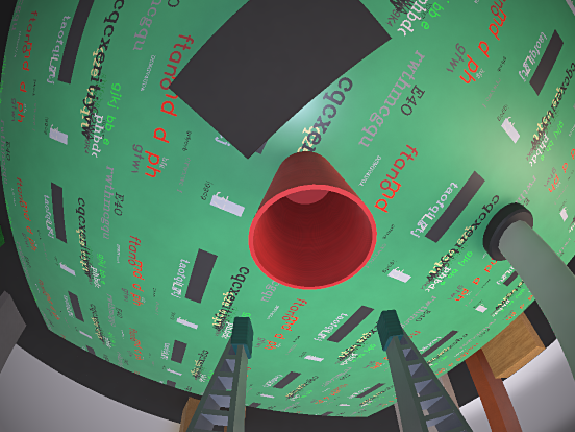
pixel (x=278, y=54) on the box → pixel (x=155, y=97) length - 12.5 centimeters
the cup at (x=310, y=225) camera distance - 23.5 centimeters
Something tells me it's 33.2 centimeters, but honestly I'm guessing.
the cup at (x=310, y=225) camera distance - 23.5 centimeters
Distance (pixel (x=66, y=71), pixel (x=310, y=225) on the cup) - 32.3 centimeters
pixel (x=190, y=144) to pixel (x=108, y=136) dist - 10 centimeters
